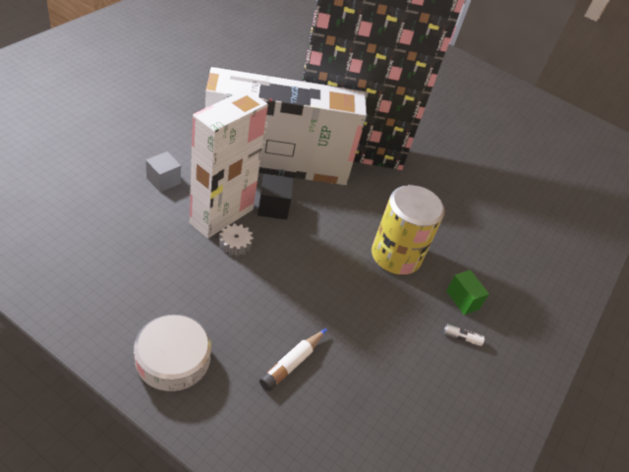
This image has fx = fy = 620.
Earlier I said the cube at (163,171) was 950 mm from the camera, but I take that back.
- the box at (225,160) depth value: 770 mm
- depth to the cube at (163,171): 876 mm
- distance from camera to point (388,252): 841 mm
